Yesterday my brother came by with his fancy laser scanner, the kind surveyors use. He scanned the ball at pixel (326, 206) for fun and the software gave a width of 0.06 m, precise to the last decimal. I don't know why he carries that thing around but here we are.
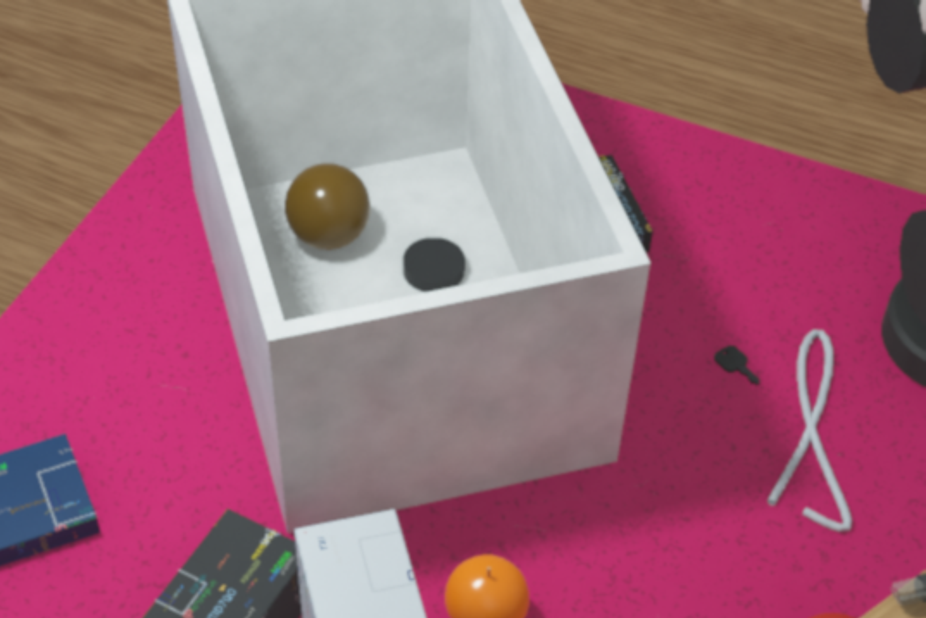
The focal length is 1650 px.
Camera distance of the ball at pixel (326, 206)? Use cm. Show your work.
Physical size: about 6.0 cm, as given
Edge pixels: (285, 206), (369, 206)
Size in pixels = 369 - 285 = 84 px
Depth = focal length * physical size / size in pixels = 1650 * 6.0 / 84 = 117.9 cm
